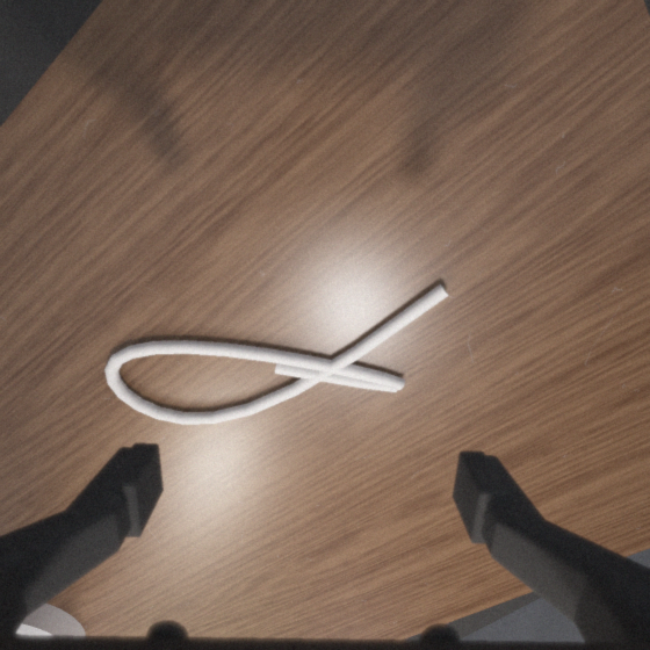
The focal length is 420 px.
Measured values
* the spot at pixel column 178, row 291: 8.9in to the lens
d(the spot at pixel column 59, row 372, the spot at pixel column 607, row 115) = 12.3in
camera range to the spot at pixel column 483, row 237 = 8.2in
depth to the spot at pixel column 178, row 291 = 8.9in
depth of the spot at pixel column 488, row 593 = 13.8in
